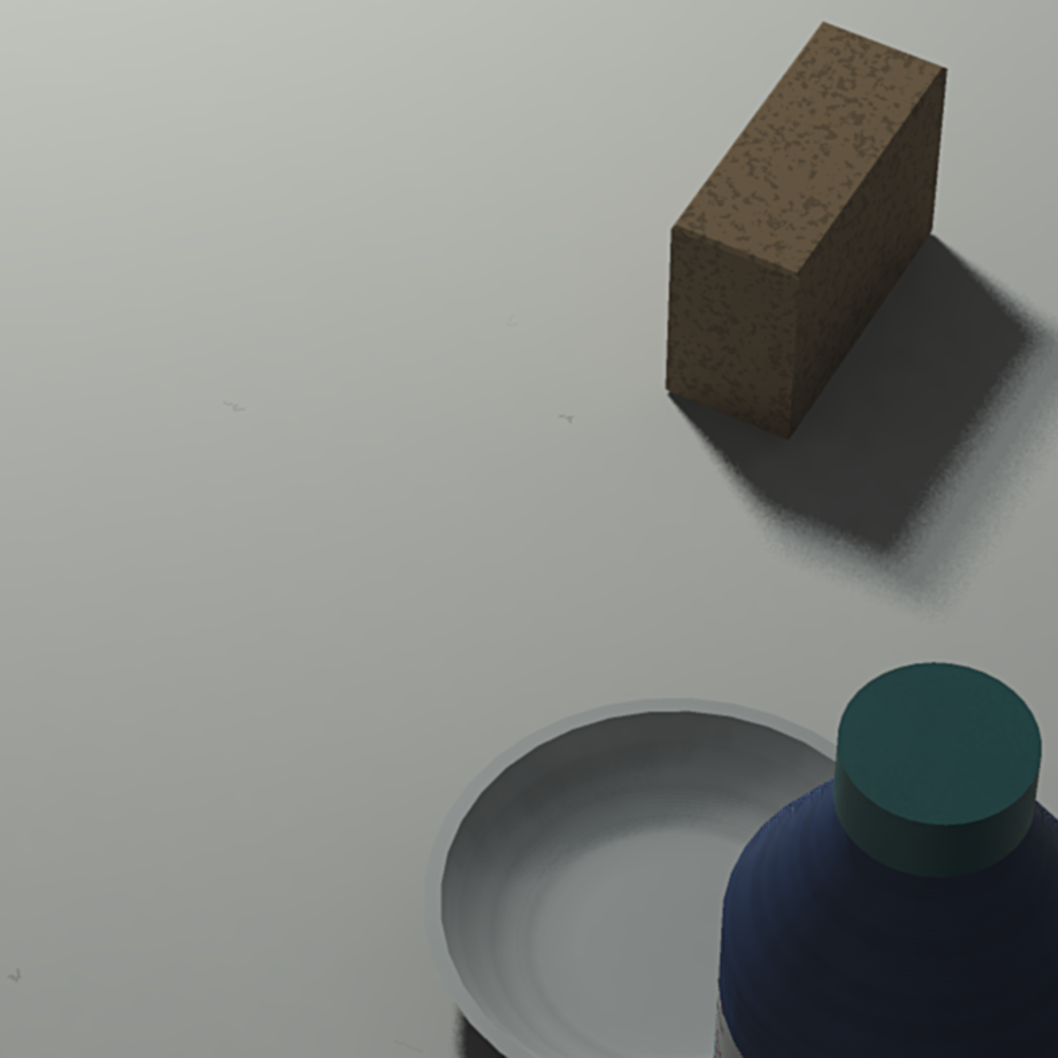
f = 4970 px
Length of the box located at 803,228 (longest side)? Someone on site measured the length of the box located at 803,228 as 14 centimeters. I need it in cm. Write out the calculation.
True size = 14.0 cm (your figure)
Answer: 14.0 cm
